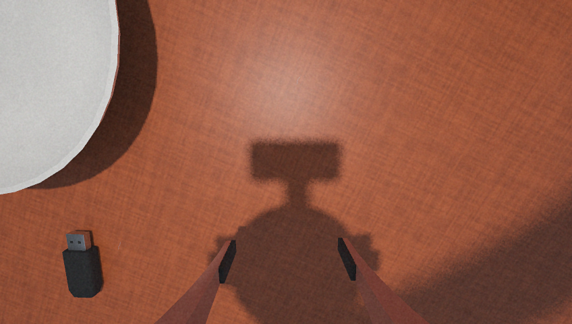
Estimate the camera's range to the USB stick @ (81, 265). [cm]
approx. 14.3 centimetres
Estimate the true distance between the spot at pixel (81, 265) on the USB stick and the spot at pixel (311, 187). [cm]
approx. 16.3 centimetres
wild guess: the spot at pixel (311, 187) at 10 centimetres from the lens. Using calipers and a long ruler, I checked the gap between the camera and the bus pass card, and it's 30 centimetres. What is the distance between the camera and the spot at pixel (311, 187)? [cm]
approx. 14 centimetres
